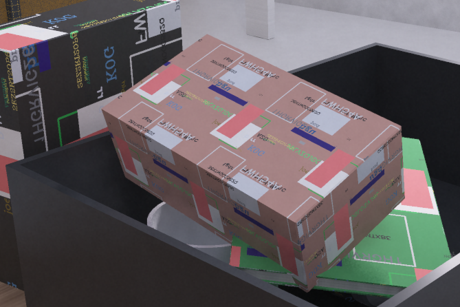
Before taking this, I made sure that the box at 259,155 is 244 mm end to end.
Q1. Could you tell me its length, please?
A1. 244 mm

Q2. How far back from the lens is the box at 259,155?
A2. 729 mm

